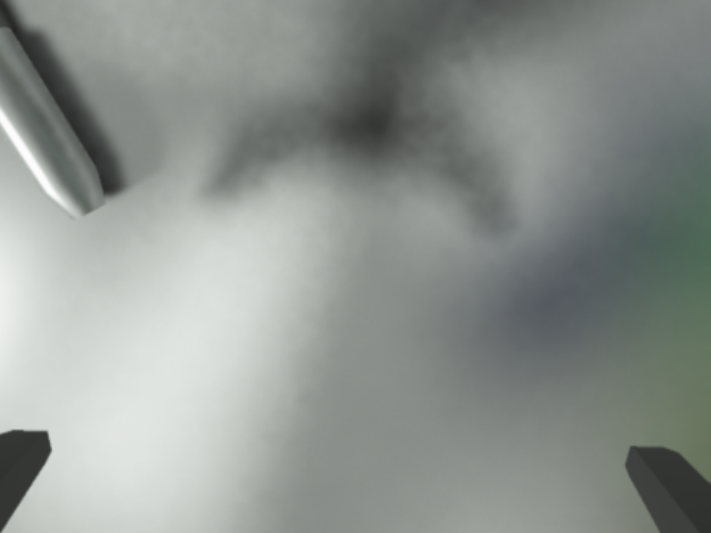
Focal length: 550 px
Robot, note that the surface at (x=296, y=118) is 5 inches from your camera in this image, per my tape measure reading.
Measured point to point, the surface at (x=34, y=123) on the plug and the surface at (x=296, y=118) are 2.2 inches apart.
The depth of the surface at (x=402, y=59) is 4.8 inches.
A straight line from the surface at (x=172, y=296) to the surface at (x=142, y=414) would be 1.6 inches long.
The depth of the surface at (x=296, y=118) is 5 inches.
